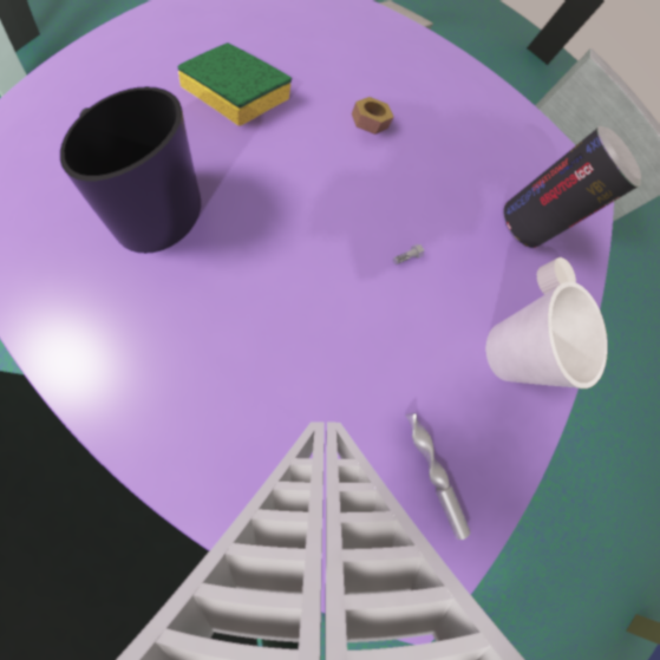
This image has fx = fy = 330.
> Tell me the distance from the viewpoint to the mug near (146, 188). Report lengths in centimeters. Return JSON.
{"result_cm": 14}
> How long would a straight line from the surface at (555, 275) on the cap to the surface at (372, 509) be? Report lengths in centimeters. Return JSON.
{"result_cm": 27.2}
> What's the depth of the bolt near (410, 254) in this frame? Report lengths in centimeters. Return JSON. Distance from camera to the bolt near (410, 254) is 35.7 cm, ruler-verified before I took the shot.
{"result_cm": 35.7}
